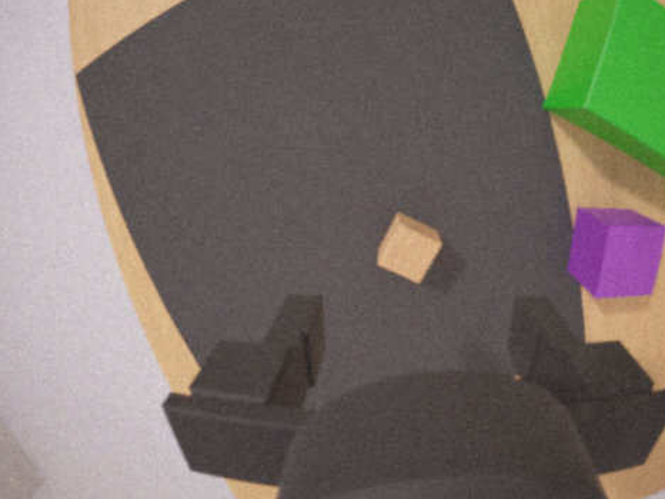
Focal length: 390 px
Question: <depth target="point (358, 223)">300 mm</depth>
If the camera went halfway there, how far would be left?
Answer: 150 mm.

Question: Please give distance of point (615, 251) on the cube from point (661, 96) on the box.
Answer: 114 mm.

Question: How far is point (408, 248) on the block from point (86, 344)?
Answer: 1888 mm.

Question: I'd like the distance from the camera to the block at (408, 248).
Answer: 266 mm.

